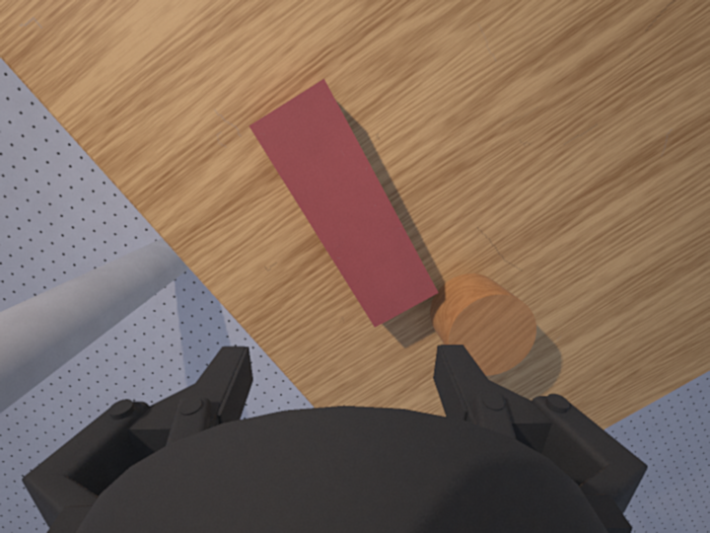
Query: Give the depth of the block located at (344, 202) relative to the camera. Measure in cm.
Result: 15 cm
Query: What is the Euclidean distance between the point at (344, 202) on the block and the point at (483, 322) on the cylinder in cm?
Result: 8 cm
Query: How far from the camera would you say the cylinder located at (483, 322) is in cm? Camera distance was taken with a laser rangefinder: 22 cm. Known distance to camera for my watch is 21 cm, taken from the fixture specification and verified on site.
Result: 22 cm
